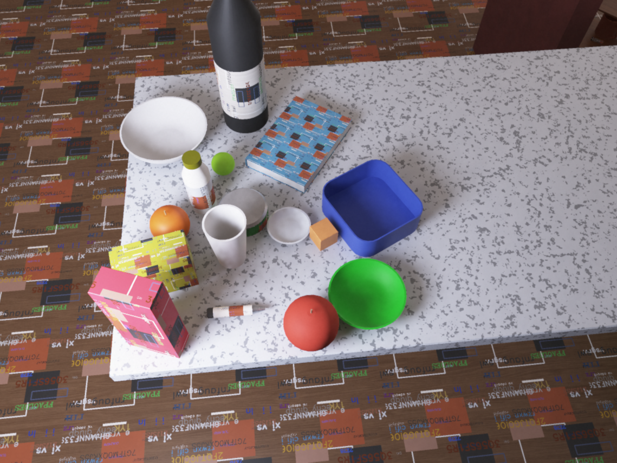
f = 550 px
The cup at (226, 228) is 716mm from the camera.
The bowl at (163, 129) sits 852mm from the camera.
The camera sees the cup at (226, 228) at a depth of 716mm.
